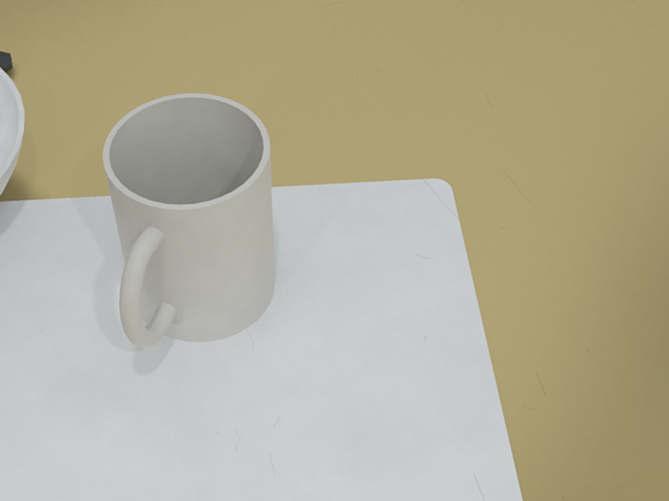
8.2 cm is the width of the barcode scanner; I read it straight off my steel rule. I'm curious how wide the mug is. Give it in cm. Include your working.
Distance ≈ 49.0 cm
Edges: (117, 225), (271, 209)
Size in the image = sqrt((271 - 117)^2 + (225 - 209)^2) = 155 px
Focal length ≈ 1010 px
Actual size = distance * size in the image / focal length = 49.0 * 155 / 1010 = 7.5 cm
